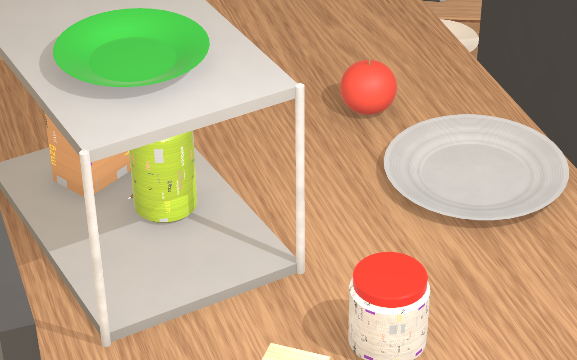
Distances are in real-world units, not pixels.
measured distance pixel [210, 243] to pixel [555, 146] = 1.6 feet
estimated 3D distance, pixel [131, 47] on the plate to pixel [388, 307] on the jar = 1.4 feet
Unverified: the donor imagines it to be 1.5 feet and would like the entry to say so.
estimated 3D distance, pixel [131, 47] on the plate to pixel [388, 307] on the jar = 1.4 feet
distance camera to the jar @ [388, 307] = 4.8 feet
